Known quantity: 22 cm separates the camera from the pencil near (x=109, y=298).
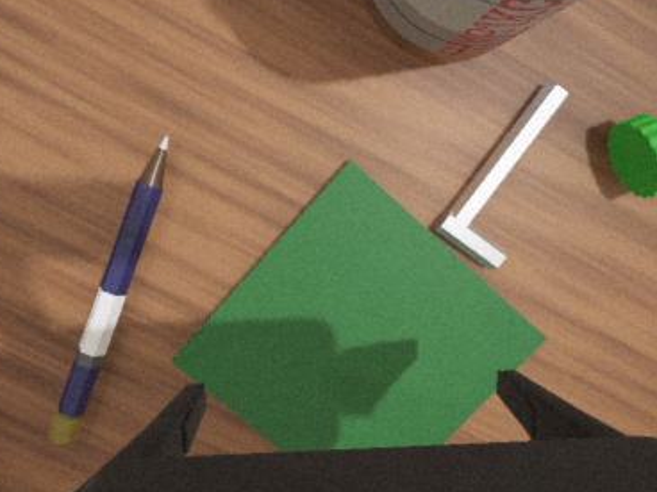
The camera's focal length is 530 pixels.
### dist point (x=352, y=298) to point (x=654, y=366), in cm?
14 cm

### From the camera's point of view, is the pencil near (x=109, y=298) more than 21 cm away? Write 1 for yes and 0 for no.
1

